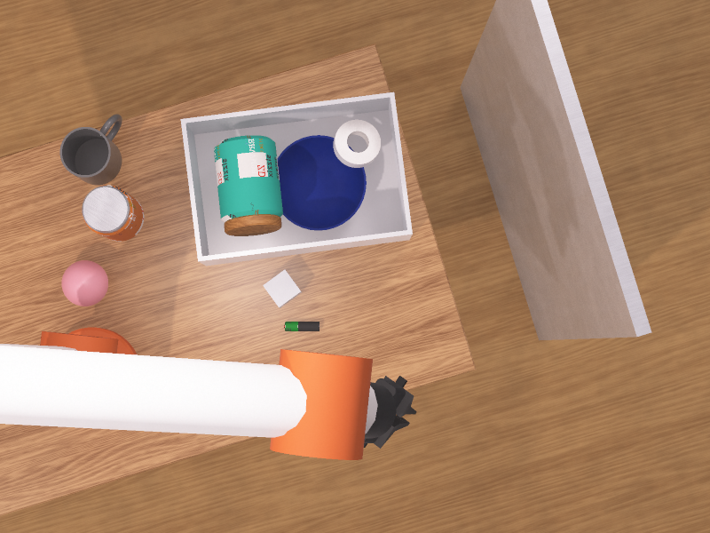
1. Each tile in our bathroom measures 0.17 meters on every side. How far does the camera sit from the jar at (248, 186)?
The jar at (248, 186) has a depth from the camera of 2.13 meters.
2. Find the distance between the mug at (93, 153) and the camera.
The camera sees the mug at (93, 153) at a depth of 2.25 meters.
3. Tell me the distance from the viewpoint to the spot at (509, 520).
Along the camera's viewing axis, the spot at (509, 520) is 3 meters out.
